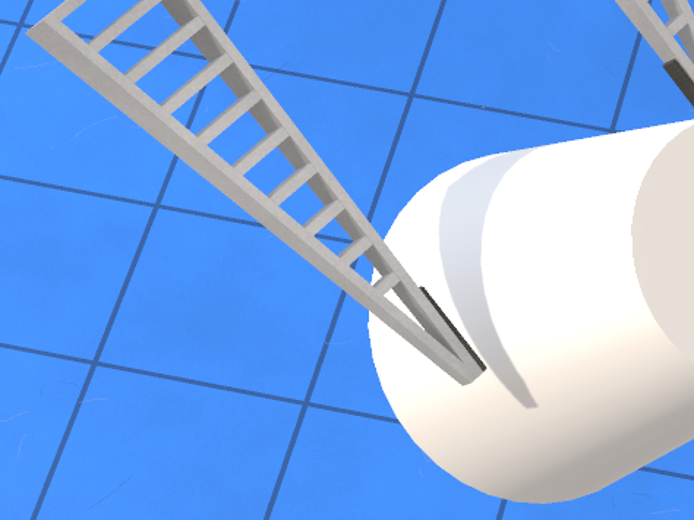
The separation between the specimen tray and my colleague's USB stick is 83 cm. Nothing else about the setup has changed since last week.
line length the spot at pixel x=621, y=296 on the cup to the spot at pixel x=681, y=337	1.5 cm
